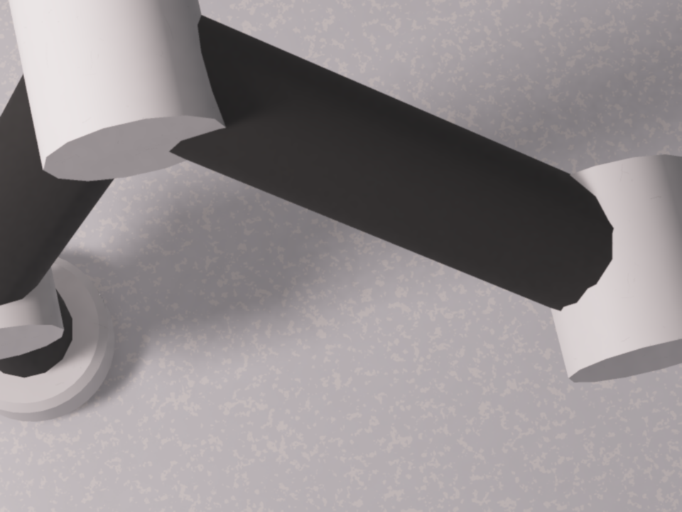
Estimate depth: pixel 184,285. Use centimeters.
111.2
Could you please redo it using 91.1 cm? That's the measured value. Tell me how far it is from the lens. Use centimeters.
91.1
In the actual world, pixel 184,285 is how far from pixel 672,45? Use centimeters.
22.5
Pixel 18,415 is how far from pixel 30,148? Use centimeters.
27.7
